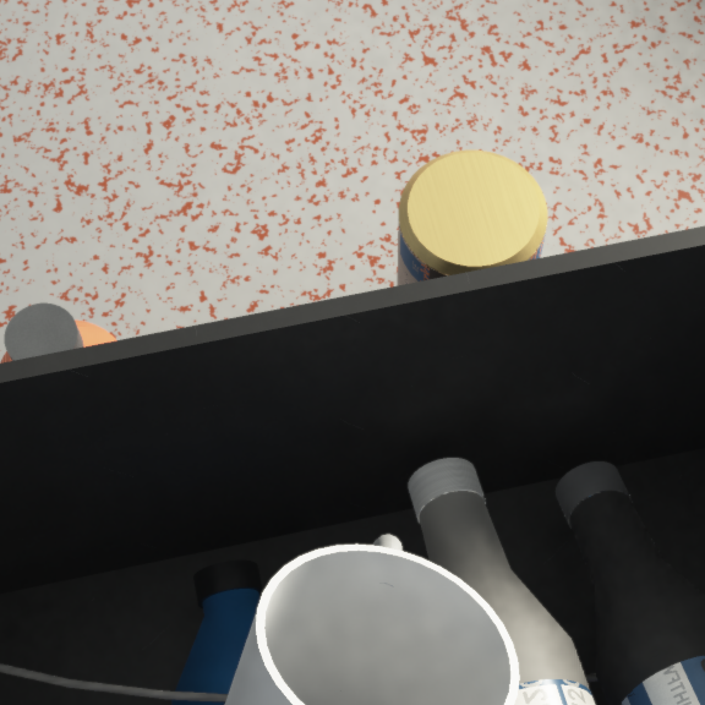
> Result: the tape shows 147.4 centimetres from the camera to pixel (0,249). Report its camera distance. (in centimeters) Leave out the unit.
147.4
